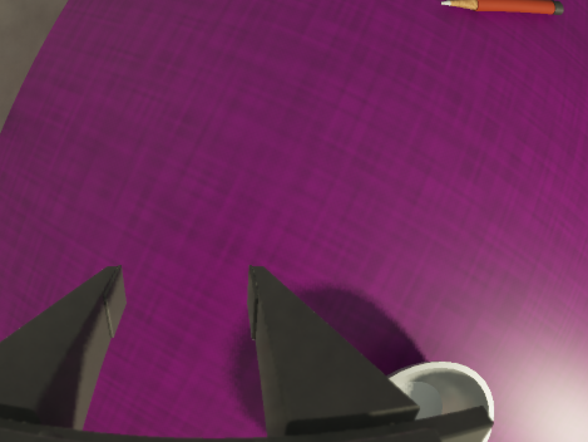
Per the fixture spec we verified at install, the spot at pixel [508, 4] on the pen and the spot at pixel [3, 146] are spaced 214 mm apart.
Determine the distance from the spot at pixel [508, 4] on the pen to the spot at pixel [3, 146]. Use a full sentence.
A string stretched from the spot at pixel [508, 4] on the pen to the spot at pixel [3, 146] would measure 214 mm.
